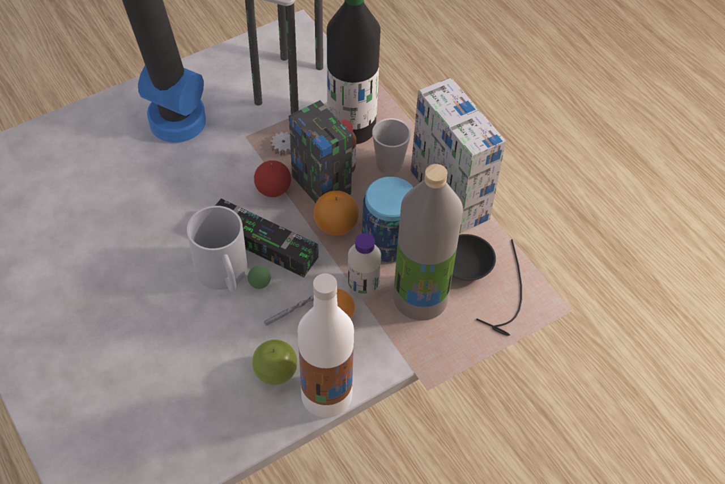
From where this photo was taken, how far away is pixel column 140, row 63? 2.84 meters.
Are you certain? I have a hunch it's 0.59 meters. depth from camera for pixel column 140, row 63 2.84 meters.
